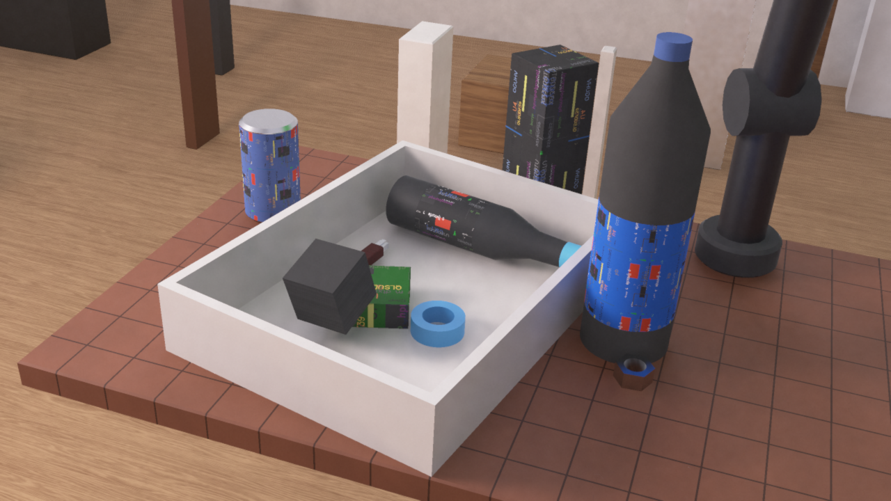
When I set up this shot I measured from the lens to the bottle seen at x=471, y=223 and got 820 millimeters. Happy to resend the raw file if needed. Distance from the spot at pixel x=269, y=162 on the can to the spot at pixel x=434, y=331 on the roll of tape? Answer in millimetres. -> 237
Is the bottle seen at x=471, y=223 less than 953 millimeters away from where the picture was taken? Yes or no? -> Yes
